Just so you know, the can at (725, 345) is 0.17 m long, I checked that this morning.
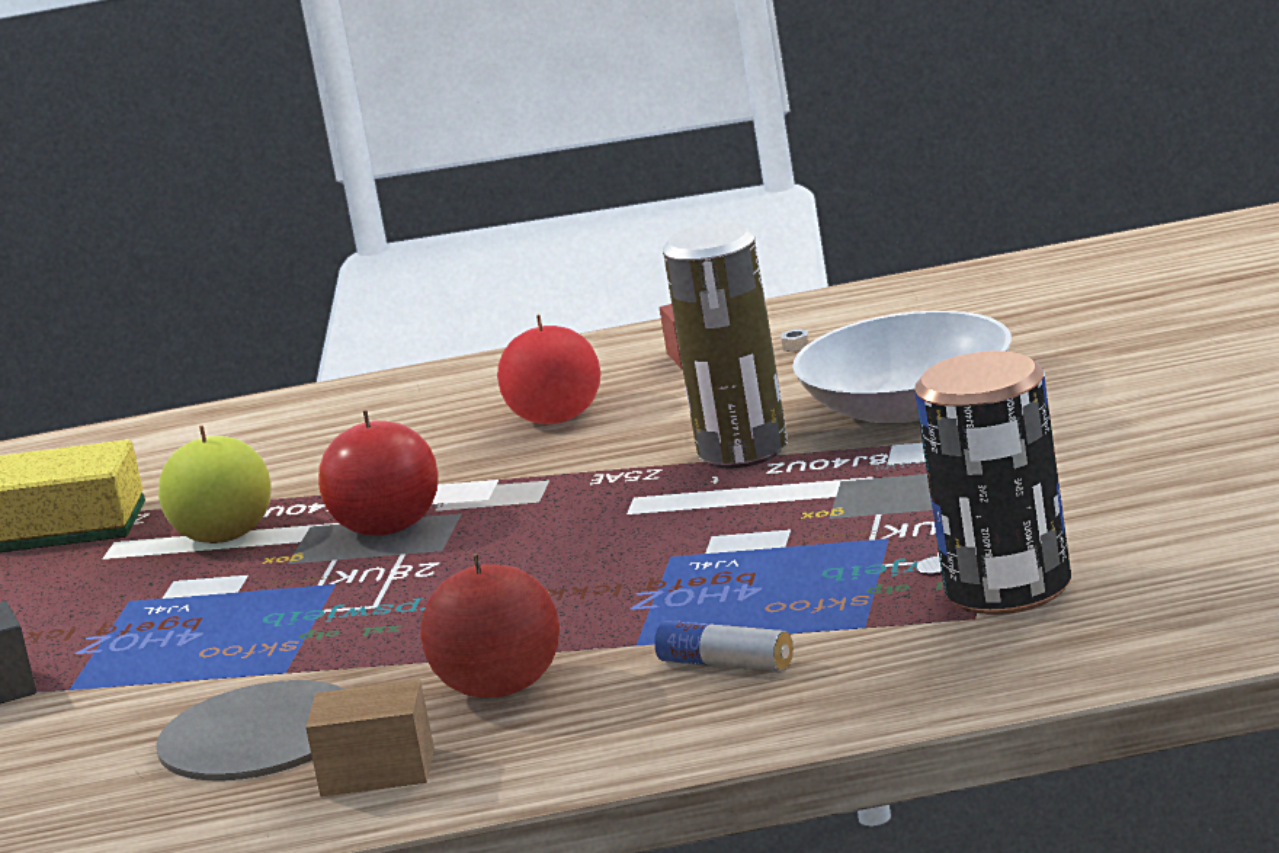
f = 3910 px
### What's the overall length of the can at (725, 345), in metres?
0.17

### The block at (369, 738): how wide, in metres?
0.07

